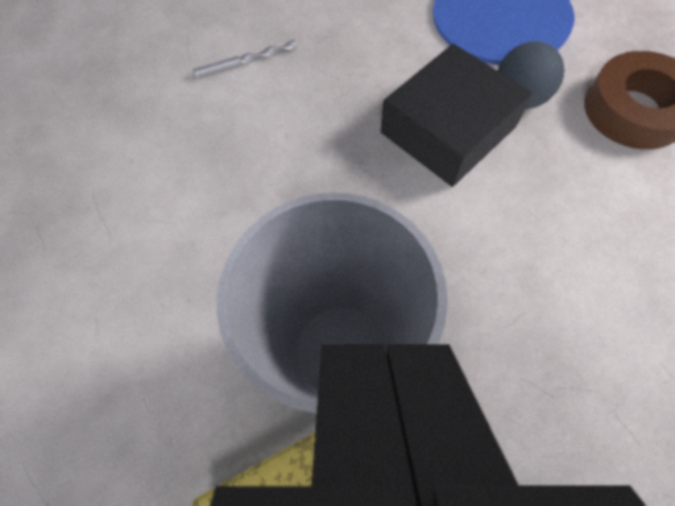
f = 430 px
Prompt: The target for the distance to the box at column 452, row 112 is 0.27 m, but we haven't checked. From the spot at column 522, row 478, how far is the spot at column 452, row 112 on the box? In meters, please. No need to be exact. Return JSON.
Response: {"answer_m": 0.19}

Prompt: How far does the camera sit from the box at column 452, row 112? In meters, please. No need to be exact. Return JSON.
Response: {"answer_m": 0.25}

